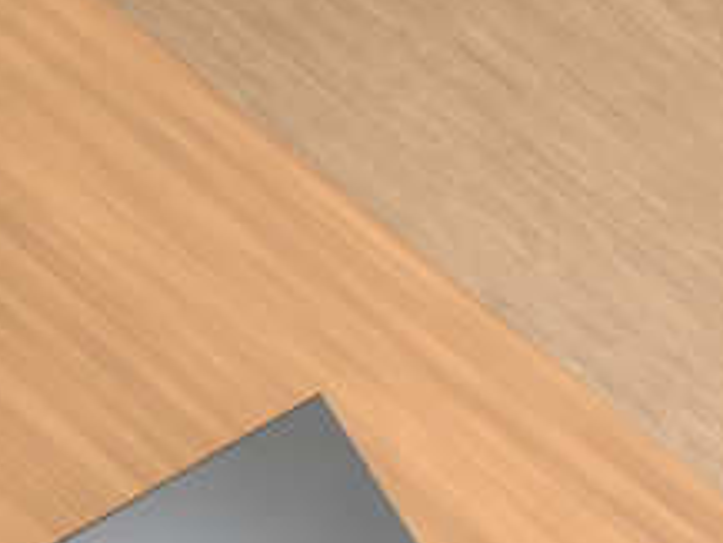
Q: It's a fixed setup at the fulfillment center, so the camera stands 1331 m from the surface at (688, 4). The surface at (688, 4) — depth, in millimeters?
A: It looks closer to 1331 mm, so I'd double-check that 1331 m.
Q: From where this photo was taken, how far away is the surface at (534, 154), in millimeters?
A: about 1163 mm
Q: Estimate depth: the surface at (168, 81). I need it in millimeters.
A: about 324 mm
